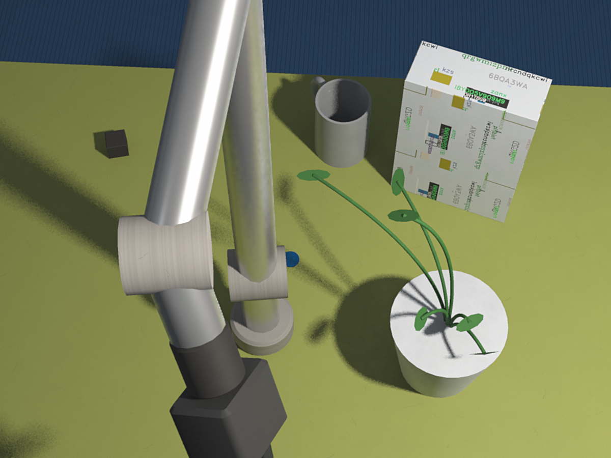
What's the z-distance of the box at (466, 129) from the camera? 120.8cm from the camera.
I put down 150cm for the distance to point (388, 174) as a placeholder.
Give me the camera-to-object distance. It's 138.2cm away.
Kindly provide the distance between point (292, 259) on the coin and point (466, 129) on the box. Estimated: 27.7cm.
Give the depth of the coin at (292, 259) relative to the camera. The coin at (292, 259) sits about 131.9cm away.
